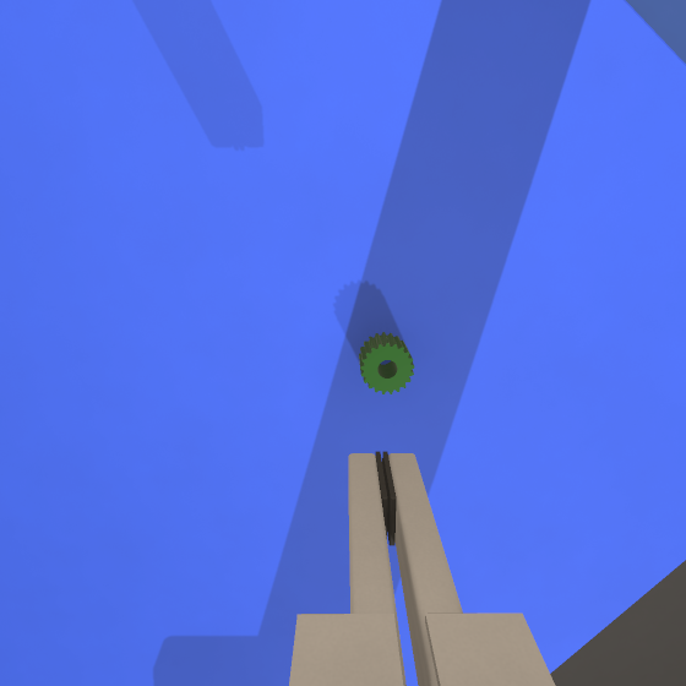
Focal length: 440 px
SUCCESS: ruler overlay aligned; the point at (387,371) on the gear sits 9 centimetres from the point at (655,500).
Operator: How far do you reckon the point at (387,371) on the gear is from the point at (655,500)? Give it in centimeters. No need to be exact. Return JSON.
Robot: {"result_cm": 9}
